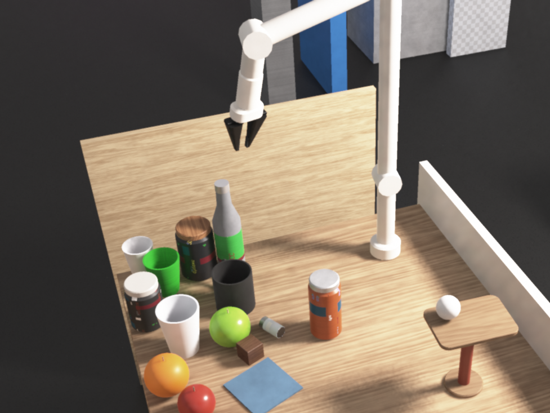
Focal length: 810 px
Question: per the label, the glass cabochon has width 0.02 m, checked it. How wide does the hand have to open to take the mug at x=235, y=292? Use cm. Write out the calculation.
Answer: Distance ≈ 166.0 cm
Endpoints: (213, 289), (253, 284)
Size in the image = √((253 − 213)² + (289 − 284)²) = 40 px
Real size = distance × size in the image / focal length = 166.0 × 40 / 810 = 8.2 cm
